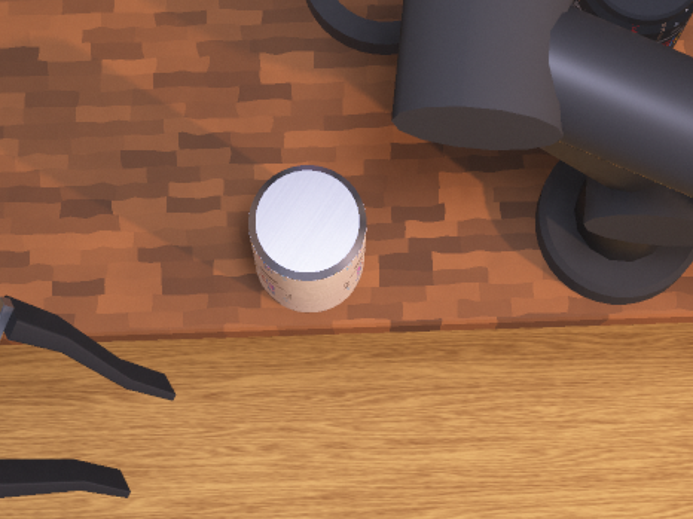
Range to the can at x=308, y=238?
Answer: 1.2 meters
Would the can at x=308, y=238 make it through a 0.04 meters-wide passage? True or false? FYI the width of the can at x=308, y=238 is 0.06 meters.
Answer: false
